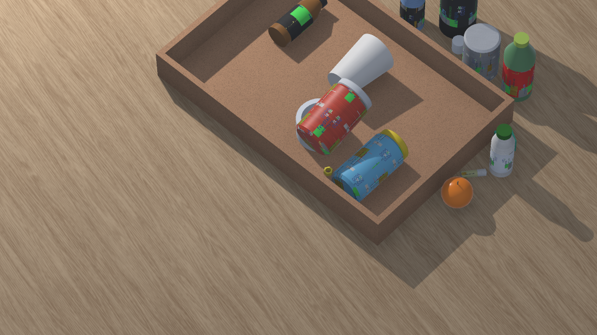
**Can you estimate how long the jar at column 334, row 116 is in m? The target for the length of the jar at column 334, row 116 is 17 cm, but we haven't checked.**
0.15 m

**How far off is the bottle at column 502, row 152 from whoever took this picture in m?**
5.07 m

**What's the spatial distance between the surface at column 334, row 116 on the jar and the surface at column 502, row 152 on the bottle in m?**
0.33 m

